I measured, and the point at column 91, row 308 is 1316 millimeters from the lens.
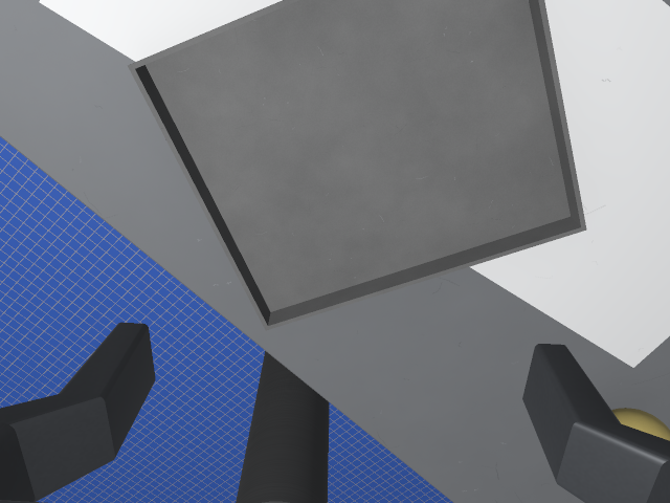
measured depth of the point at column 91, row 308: 1316 millimeters
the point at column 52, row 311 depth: 1321 millimeters
